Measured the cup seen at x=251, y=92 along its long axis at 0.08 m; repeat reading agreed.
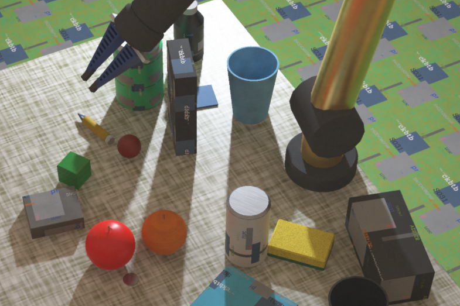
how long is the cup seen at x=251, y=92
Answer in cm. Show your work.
Physical size = 8.0 cm (given)
Answer: 8.0 cm
